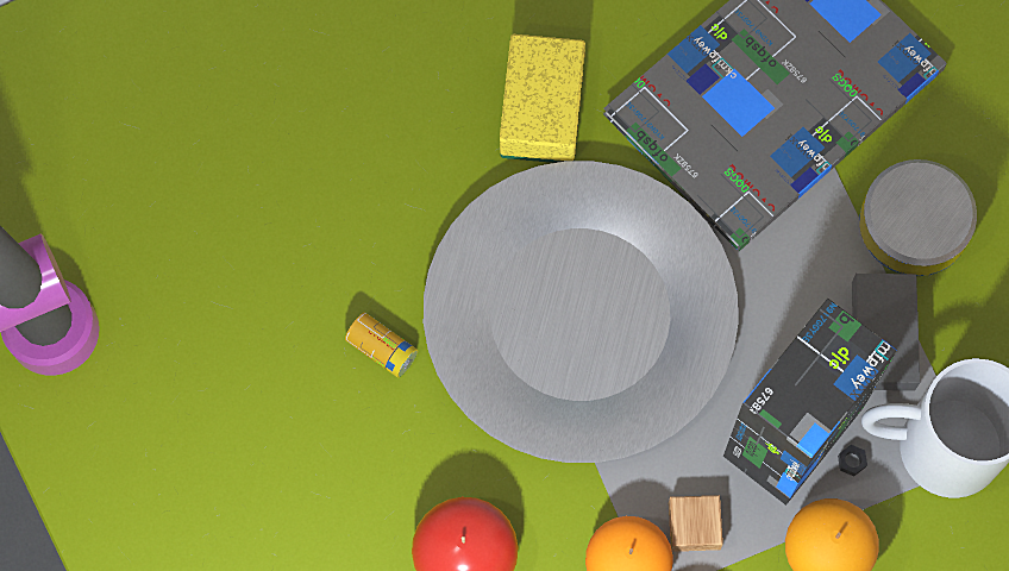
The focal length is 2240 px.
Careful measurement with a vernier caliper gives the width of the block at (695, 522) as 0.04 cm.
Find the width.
About 0.04 m, going by the photo. Is 0.04 cm a typo?
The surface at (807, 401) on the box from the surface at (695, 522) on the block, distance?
About 0.17 m.
